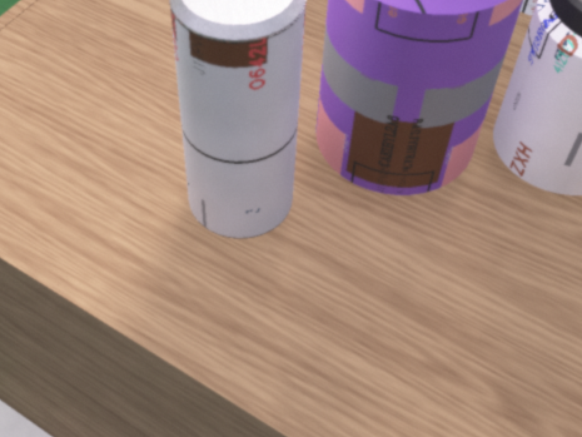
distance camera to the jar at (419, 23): 342 mm
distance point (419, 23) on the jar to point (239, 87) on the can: 77 mm
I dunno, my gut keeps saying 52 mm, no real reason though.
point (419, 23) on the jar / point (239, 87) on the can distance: 77 mm
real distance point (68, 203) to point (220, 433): 141 mm
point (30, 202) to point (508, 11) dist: 247 mm
